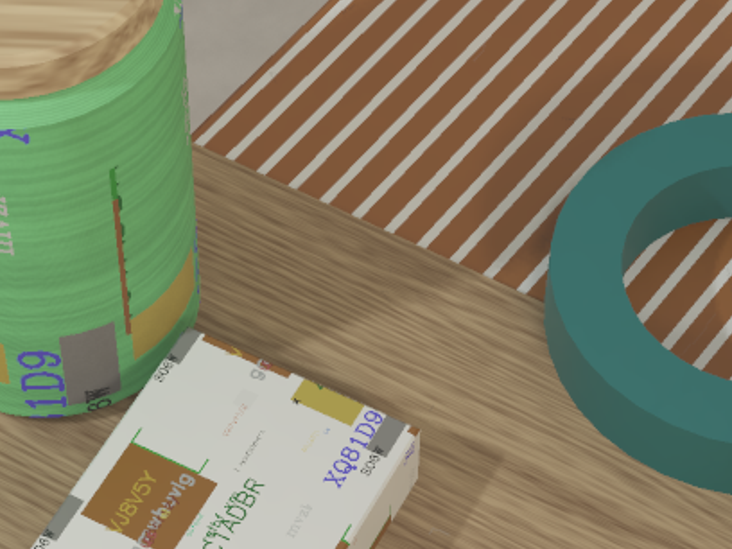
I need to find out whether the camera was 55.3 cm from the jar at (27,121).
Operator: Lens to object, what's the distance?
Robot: 59.5 cm
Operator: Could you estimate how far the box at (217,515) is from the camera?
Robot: 65.1 cm
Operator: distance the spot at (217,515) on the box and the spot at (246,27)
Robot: 134.6 cm
